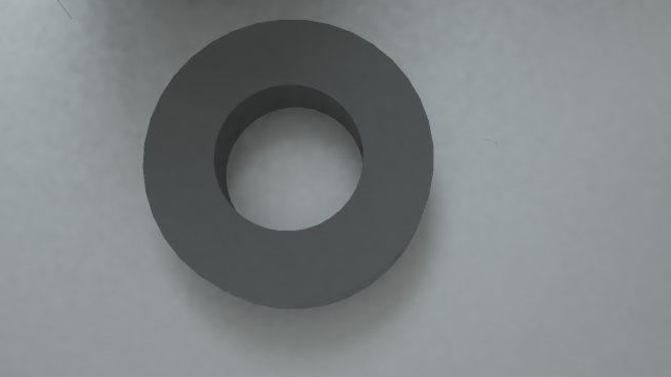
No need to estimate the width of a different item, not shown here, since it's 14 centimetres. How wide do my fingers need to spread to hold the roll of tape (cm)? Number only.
6.2
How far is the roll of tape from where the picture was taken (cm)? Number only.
21.4
